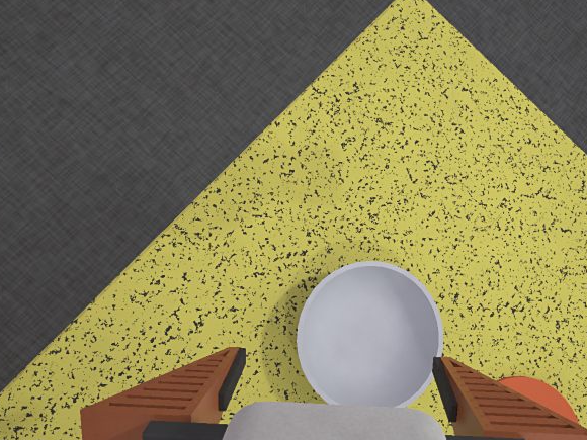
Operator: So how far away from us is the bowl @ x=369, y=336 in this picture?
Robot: 0.305 meters
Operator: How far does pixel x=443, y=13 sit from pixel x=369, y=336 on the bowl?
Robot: 1.08 meters
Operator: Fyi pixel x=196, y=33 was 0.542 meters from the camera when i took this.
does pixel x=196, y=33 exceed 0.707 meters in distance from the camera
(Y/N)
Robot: N
